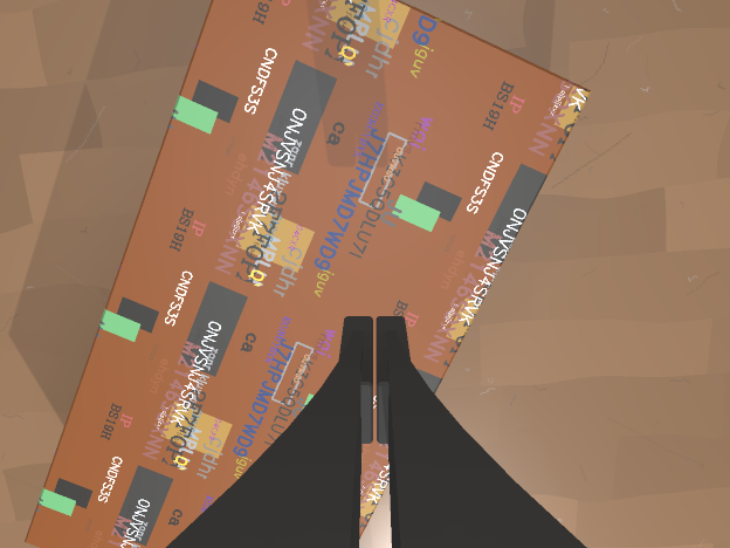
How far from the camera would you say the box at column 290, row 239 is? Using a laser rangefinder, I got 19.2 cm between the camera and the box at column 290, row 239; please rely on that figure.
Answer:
19.2 cm.
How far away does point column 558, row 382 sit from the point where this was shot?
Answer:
Depth: 25.6 cm.
